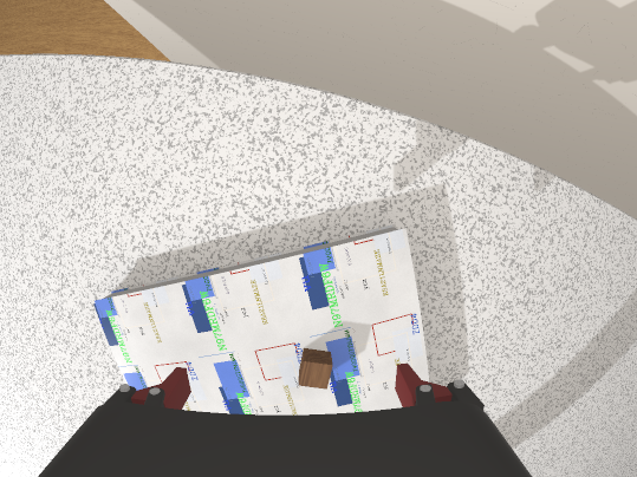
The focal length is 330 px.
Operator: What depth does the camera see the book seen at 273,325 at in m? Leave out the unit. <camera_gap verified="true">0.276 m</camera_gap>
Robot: 0.276
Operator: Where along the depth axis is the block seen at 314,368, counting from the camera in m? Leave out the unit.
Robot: 0.257
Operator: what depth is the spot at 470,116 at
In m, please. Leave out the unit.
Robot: 0.99
